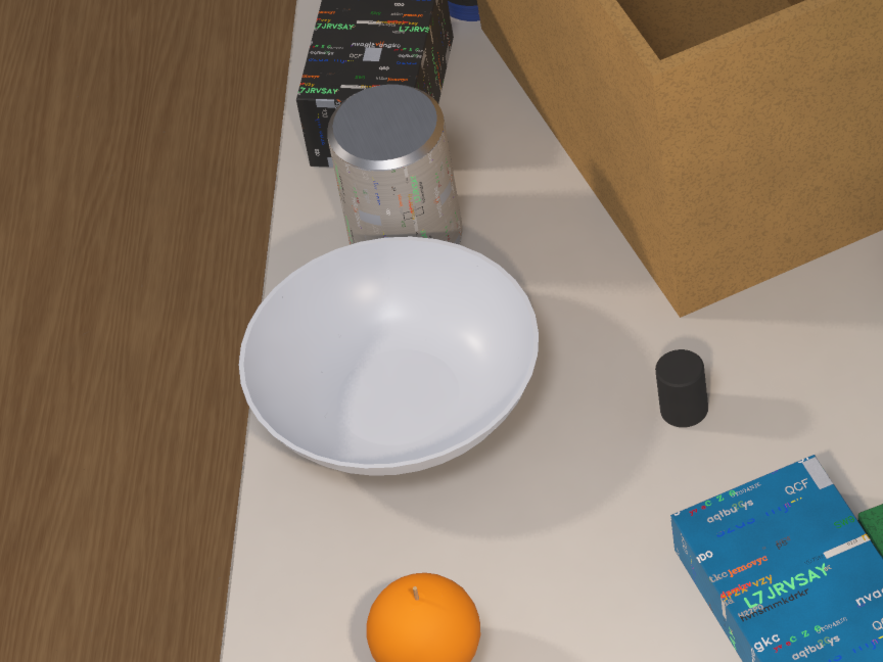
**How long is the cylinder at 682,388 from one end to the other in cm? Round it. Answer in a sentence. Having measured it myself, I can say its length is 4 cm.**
The true length of the cylinder at 682,388, not its pixel size, is 4 cm.

